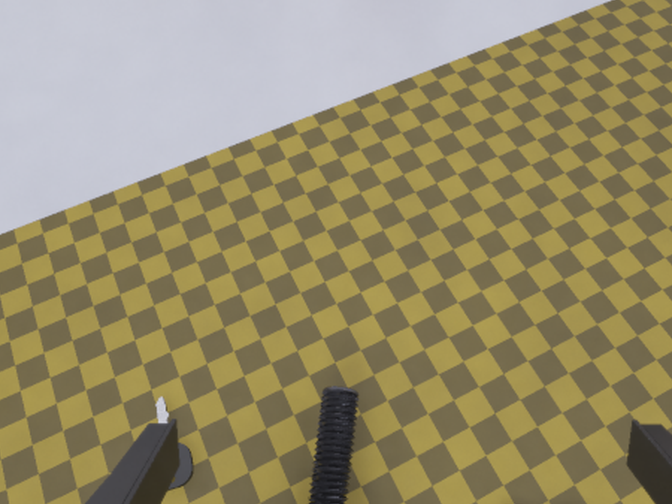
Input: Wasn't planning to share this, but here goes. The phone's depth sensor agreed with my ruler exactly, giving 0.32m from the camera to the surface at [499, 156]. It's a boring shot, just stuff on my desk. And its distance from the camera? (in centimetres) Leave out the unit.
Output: 32
